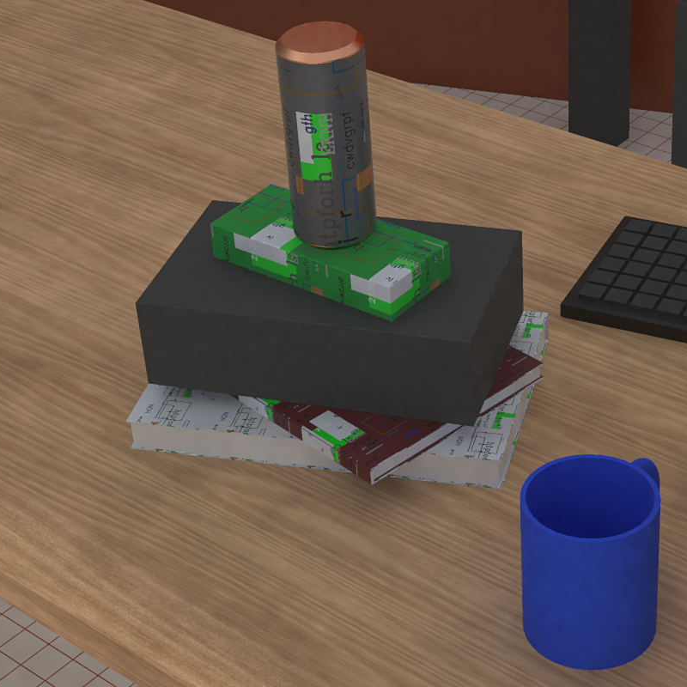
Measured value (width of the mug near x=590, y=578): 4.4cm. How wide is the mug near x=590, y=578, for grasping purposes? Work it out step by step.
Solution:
Actual size ≈ 4.4 cm (as stated)
So the width is 4.4 cm.
